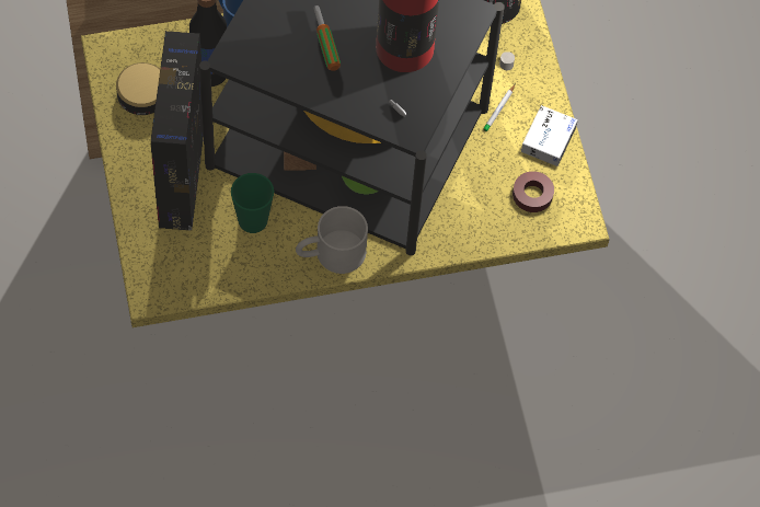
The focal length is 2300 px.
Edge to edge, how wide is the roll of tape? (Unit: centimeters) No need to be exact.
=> 7cm
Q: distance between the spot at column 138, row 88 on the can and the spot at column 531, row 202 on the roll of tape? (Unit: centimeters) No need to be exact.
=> 66cm
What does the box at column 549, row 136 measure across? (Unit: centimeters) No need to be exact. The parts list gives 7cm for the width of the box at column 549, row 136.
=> 7cm
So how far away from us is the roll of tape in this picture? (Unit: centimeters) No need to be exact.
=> 393cm
